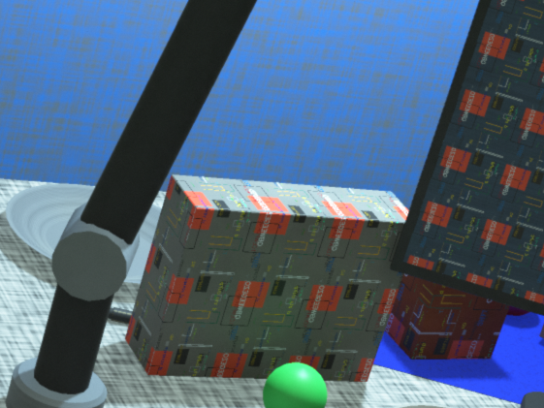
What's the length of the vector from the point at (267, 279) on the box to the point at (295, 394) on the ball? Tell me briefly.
0.11 m or so.
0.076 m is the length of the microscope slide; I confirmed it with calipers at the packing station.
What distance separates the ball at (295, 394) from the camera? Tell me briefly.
1.97 m.
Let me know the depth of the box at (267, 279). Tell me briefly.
Approximately 2.02 m.
